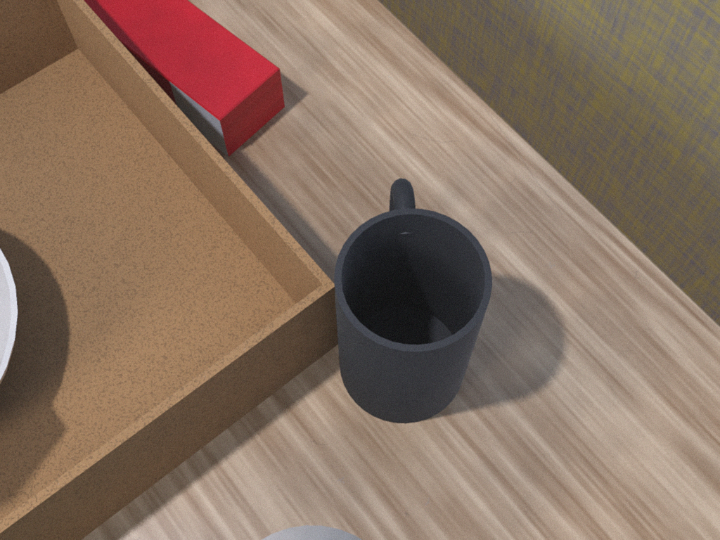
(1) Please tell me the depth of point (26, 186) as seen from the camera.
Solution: 20.1 inches
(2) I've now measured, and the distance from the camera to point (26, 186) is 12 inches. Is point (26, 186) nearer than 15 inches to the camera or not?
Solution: Yep
